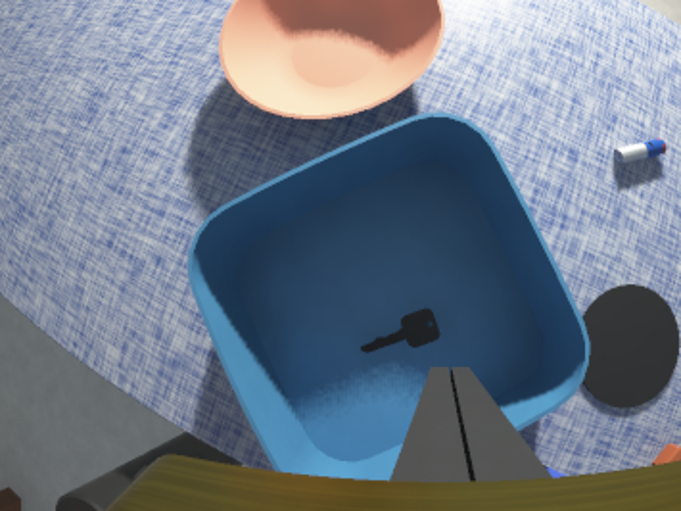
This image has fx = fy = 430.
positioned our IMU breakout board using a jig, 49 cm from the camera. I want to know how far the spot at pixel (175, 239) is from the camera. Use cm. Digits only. 32.9
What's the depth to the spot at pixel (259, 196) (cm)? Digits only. 24.9
